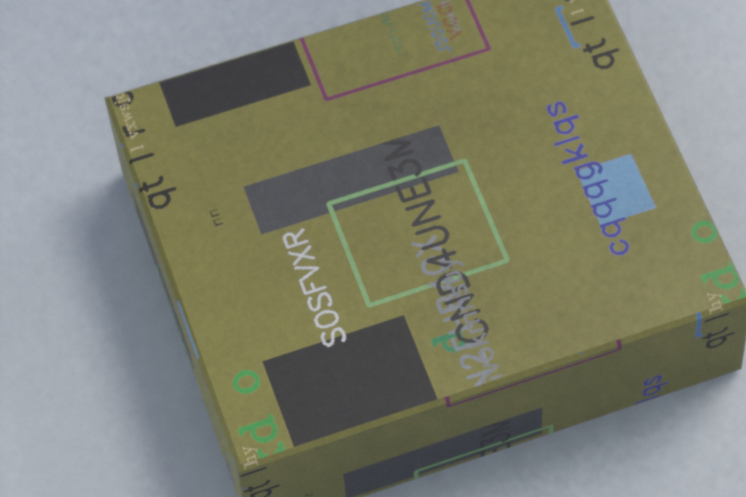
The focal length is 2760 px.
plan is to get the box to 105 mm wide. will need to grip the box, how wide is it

Something like 88 mm.

